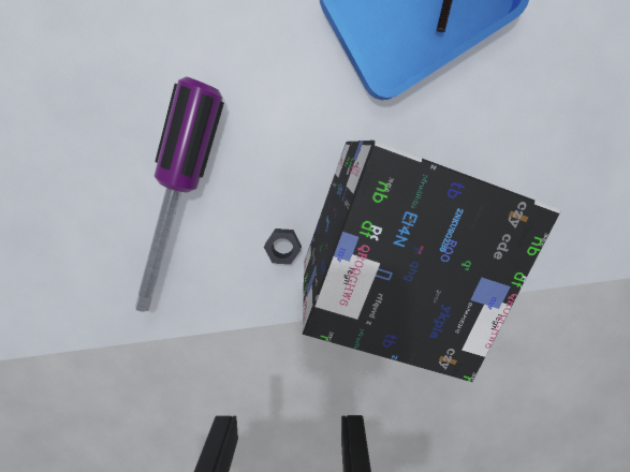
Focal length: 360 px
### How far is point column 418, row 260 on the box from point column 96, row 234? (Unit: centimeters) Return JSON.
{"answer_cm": 19}

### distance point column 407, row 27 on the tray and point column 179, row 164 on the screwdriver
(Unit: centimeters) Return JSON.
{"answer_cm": 14}

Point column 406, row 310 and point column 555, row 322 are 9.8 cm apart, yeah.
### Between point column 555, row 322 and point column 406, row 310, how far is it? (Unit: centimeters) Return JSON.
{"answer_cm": 9.8}

